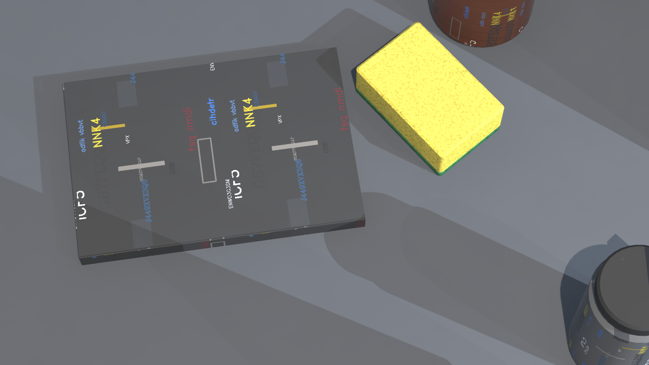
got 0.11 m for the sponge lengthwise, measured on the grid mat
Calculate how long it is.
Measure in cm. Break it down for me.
Real size ≈ 11.0 cm (from the question)
Answer: 11.0 cm
